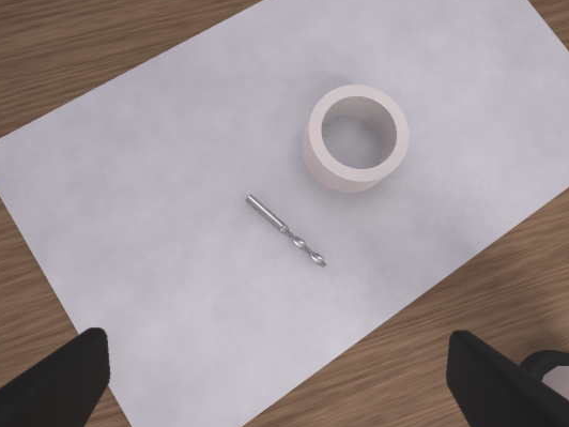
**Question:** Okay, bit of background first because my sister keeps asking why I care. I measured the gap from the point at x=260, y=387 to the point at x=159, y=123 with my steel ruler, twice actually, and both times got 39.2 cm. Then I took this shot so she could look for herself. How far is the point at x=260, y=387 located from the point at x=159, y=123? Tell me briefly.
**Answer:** Straight line: 39.2 cm.

